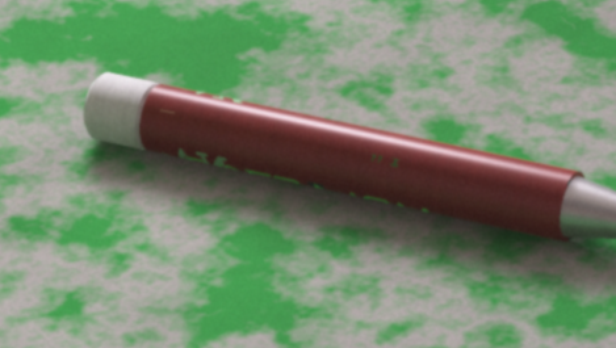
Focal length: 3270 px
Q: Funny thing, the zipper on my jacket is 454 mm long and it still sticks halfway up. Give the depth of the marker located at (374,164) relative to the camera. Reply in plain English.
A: Along the camera's viewing axis, the marker located at (374,164) is 624 mm out.
